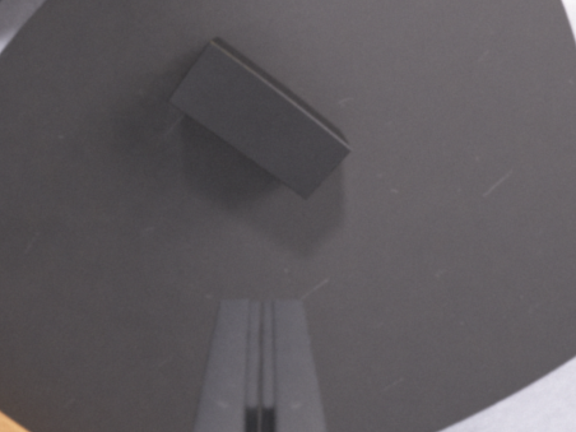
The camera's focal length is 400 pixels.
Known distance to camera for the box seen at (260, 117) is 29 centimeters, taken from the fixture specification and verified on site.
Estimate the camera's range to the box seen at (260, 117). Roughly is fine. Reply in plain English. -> The stated value is 29 centimeters.
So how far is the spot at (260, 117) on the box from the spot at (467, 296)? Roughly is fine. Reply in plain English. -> Straight line: 34 centimeters.
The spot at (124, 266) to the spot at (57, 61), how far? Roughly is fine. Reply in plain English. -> It comes to 23 centimeters.
